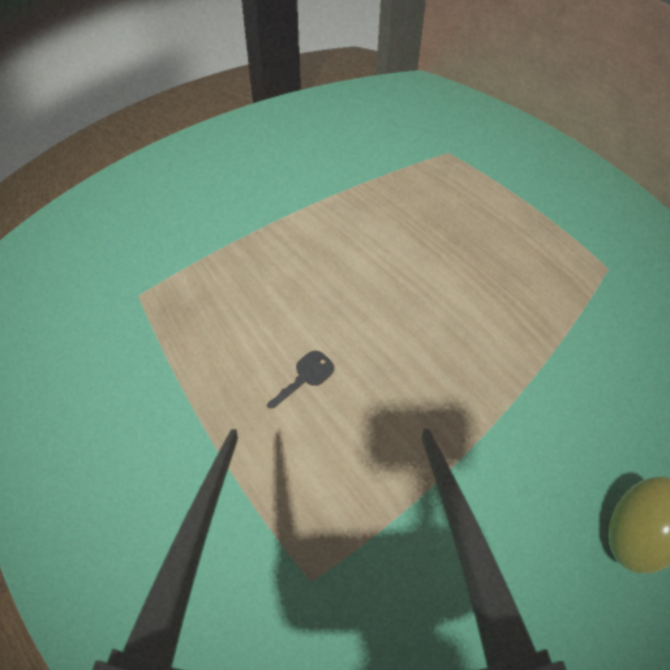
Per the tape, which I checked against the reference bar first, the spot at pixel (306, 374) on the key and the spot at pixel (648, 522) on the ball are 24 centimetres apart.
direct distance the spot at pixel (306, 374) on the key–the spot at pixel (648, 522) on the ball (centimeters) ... 24
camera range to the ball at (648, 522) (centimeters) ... 11
